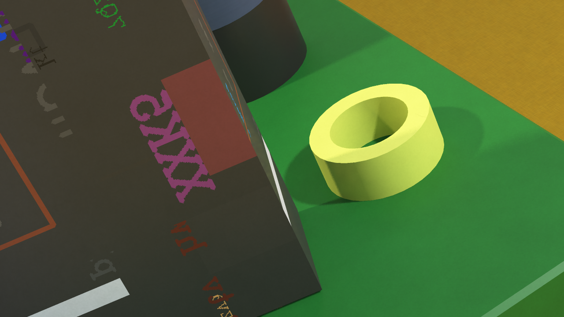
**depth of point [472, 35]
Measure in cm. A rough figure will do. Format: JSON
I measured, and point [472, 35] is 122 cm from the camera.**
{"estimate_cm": 122}

